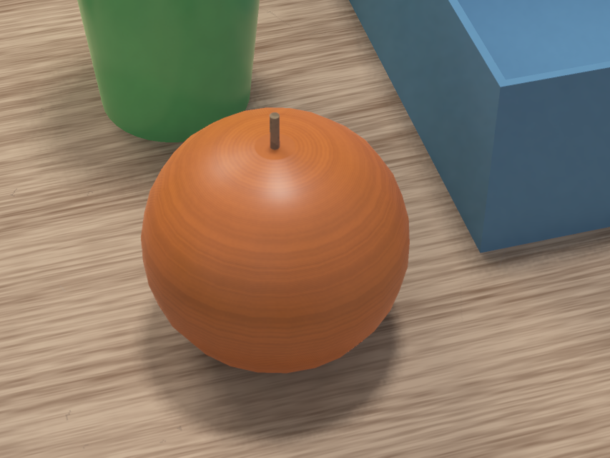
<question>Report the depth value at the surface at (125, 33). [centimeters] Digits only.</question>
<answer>45.5</answer>
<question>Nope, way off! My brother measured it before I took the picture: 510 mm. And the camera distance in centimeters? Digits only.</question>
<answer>51</answer>
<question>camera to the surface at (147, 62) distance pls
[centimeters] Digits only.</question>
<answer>51.8</answer>
